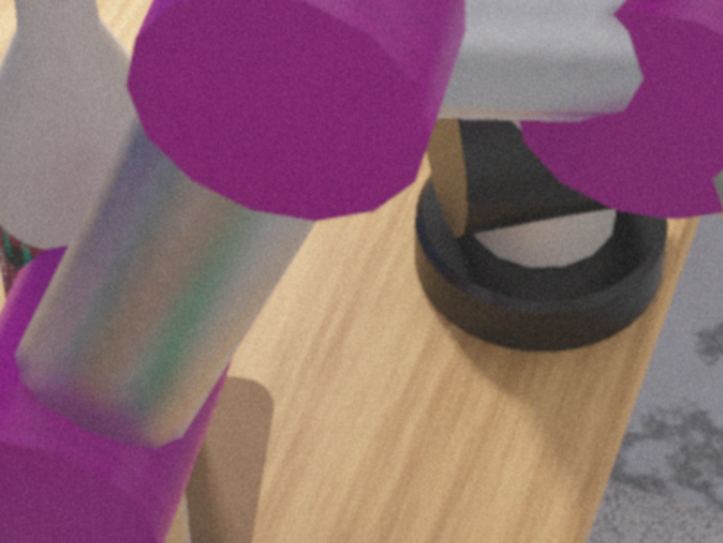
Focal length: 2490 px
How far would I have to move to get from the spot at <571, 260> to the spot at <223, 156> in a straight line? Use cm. 46.1
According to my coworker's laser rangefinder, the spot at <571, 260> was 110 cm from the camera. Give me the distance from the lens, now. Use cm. 110
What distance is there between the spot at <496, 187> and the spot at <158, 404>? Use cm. 28.4
